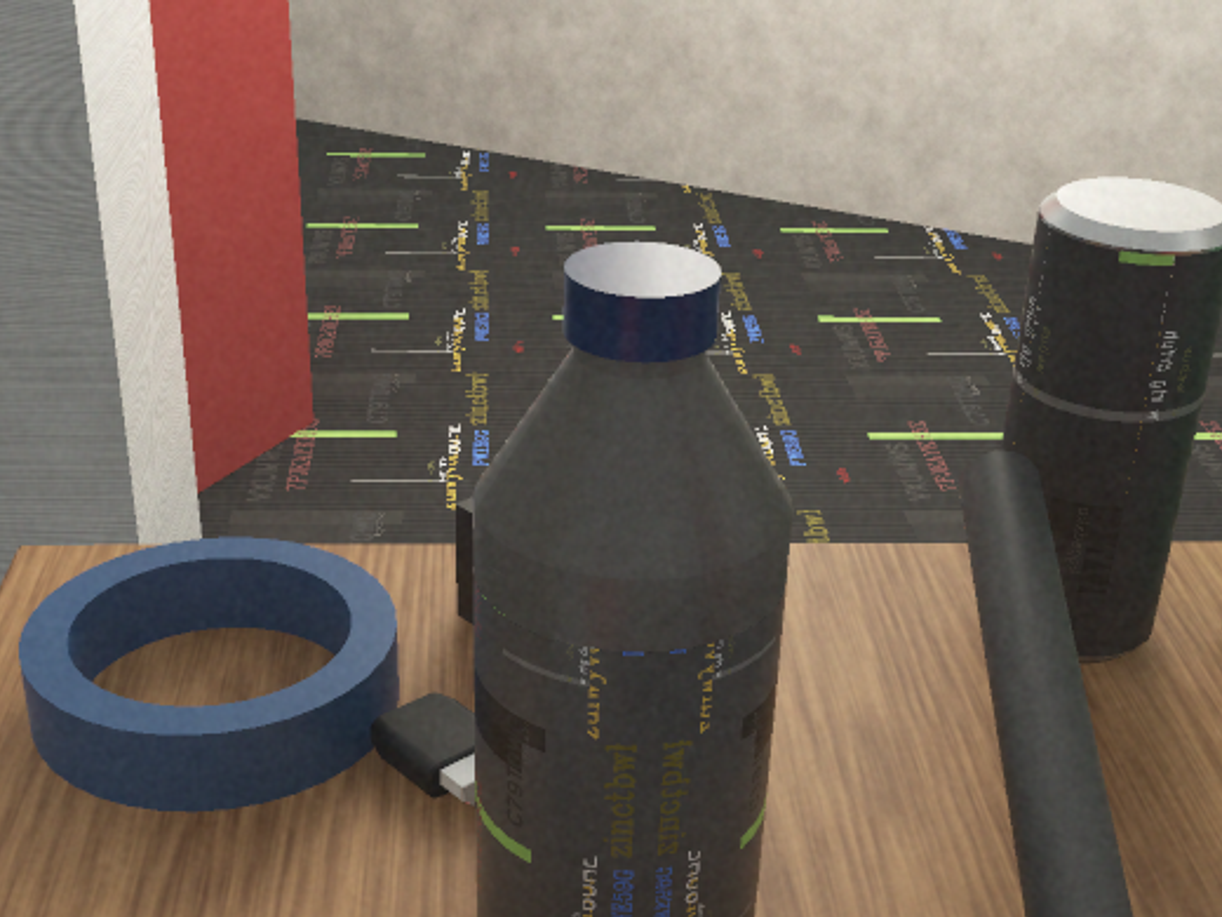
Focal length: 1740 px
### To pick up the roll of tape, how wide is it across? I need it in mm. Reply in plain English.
About 97 mm.

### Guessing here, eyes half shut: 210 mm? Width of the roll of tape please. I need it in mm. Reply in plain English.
It measures about 97 mm.

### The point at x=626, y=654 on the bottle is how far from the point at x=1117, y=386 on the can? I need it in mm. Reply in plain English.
approx 199 mm

